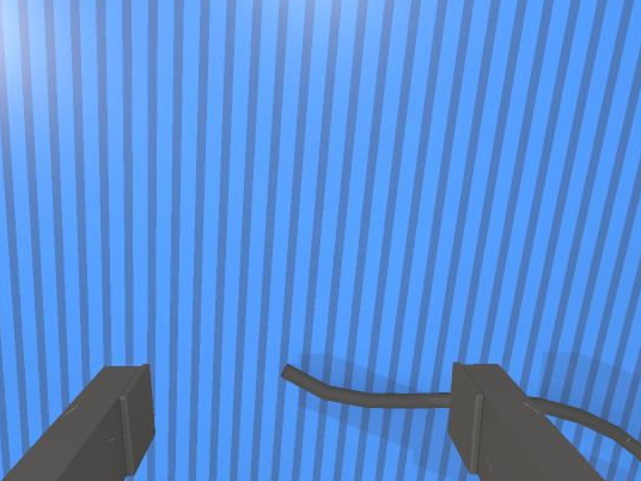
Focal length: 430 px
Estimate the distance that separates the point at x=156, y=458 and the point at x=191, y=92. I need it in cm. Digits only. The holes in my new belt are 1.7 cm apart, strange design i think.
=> 15.6
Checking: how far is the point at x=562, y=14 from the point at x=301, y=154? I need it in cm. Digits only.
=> 10.3
